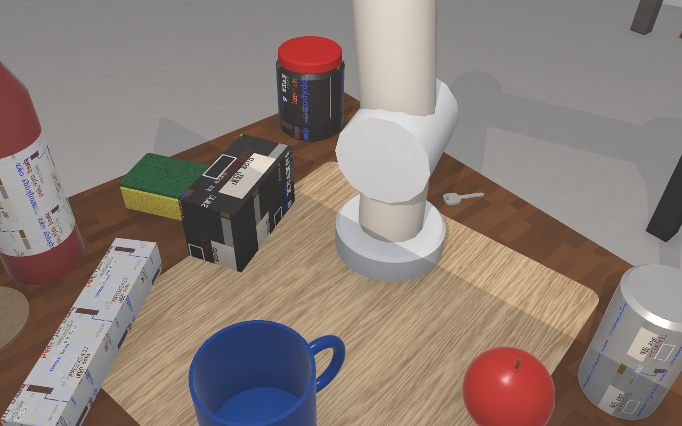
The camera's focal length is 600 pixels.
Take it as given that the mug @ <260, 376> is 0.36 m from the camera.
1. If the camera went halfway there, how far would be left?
0.18 m
